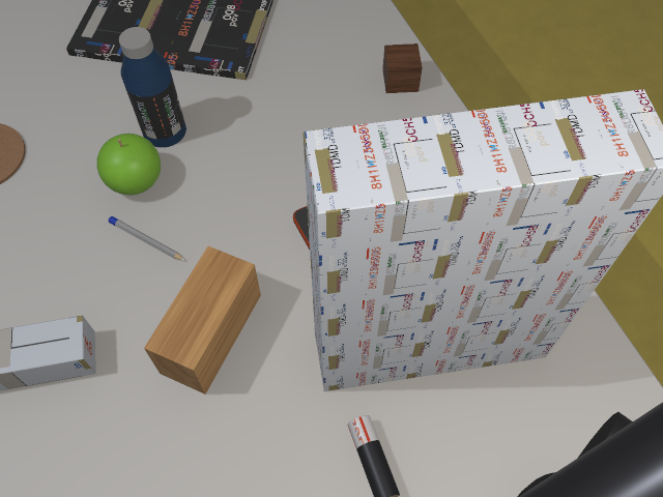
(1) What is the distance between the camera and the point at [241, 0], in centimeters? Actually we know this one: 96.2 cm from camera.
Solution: 96.2 cm.
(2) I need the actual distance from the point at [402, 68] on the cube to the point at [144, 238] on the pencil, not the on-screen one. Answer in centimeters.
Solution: About 37.3 cm.
